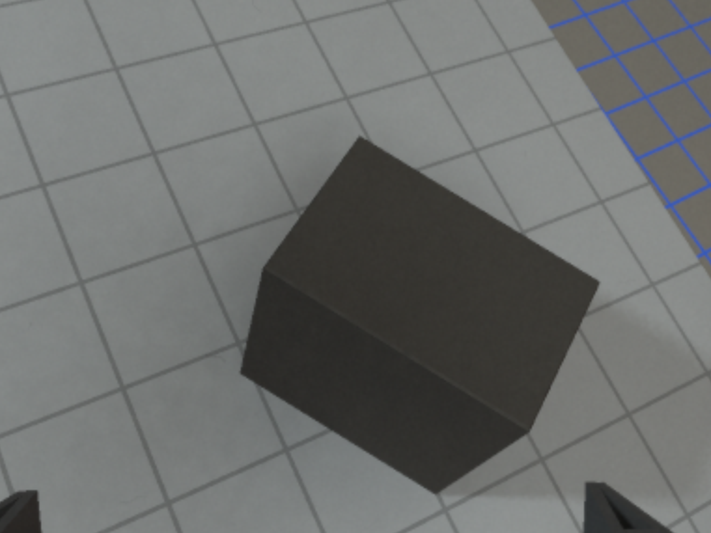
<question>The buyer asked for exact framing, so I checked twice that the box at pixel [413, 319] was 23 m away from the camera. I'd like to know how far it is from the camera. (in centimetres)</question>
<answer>About 23.3cm, going by the photo. Is 23 m a typo?</answer>
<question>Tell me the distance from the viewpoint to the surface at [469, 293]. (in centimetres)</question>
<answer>23.9cm</answer>
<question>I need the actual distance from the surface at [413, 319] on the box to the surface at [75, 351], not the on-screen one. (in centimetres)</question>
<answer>13.8cm</answer>
